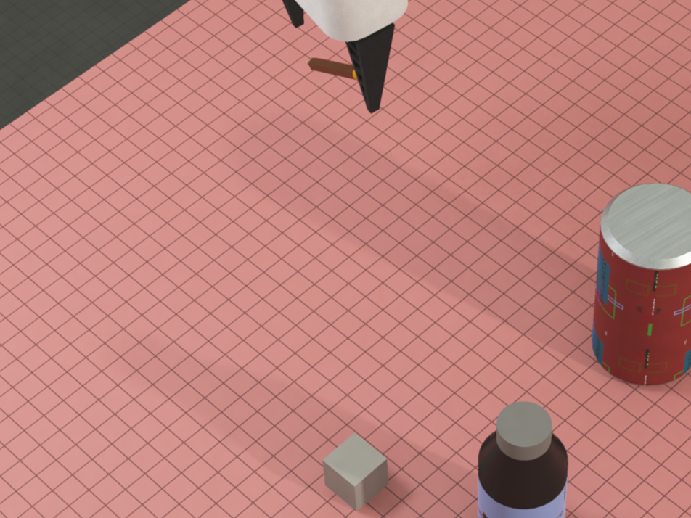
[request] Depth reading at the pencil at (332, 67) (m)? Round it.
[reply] Around 1.21 m.
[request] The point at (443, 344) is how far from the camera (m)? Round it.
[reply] Looks like 1.28 m.
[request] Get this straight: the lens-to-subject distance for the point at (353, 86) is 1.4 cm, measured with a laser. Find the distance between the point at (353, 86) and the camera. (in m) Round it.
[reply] 1.4 cm can't be right. It looks like about 1.42 m.
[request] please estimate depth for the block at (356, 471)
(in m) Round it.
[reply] It's 1.19 m away.
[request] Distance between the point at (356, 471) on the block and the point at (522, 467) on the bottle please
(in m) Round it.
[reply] Somewhere around 0.13 m.
